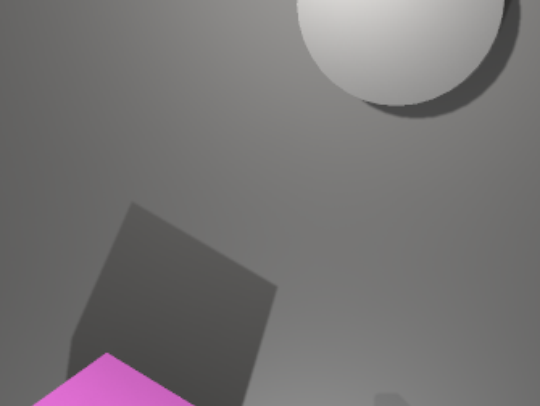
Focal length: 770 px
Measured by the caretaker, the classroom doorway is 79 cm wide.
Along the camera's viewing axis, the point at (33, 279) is 28.9 cm out.
